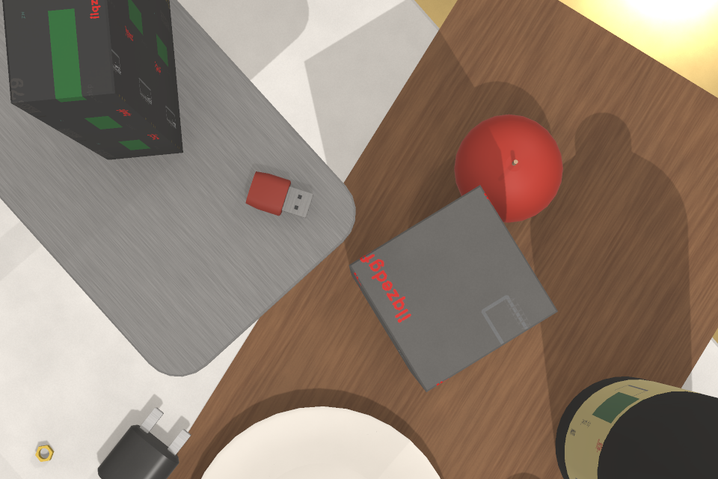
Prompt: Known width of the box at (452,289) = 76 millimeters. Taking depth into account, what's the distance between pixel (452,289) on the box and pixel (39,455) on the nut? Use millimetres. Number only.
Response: 339

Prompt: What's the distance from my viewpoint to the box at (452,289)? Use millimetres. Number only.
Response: 672

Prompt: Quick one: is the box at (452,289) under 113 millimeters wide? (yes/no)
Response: yes

